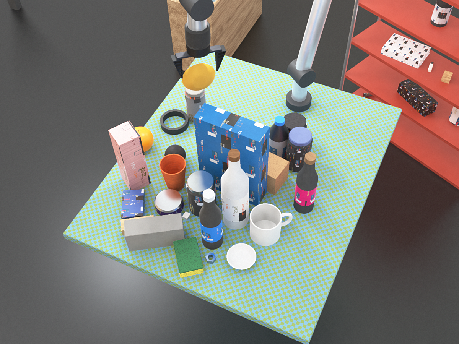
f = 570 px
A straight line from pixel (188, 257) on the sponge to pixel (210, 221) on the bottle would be 0.14 m long.
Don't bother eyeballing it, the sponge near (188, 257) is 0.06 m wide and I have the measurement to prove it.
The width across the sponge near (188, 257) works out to 0.06 m.
